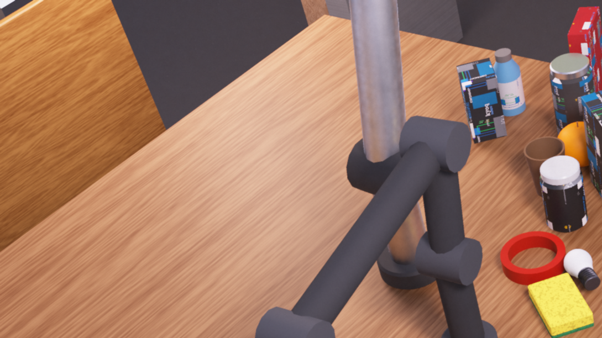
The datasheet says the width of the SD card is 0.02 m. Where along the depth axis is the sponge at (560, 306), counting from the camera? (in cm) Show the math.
Real span: about 7.0 cm
Endpoints: (540, 317), (581, 294)
Span in pixels = sqrt((581 - 540)^2 + (317 - 294)^2) = 47 px
Focal length: about 1040 px
Distance = focal length * real span / span in pixels = 1040 * 7.0 / 47 = 154.9 cm
